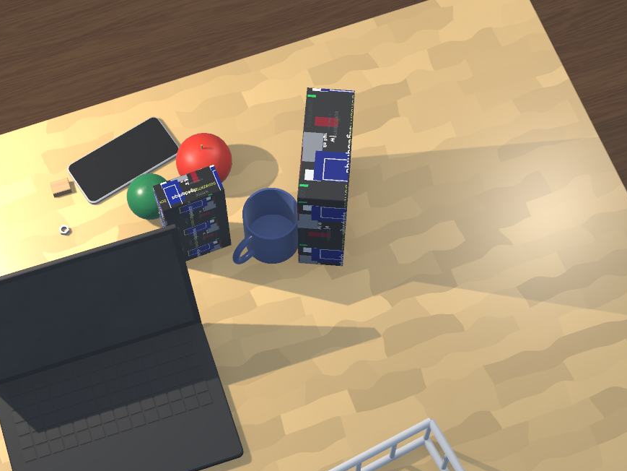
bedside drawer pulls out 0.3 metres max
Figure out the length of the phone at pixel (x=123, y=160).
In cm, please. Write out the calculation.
Distance from the camera: about 198.3 cm
Edge pixels: (78, 187), (169, 133)
Apparent size = sqrt((169 - 78)^2 + (187 - 133)^2) = 106 px
Focal length: about 1350 px
True size = distance from the camera * apparent size / focal length = 198.3 * 106 / 1350 = 15.6 cm
